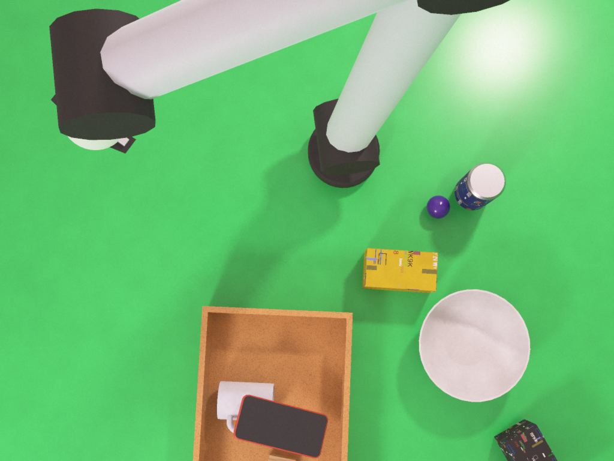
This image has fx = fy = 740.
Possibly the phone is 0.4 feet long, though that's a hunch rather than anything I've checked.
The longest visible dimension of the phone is 0.5 feet.
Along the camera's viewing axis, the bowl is 4.4 feet out.
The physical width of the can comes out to 0.2 feet.
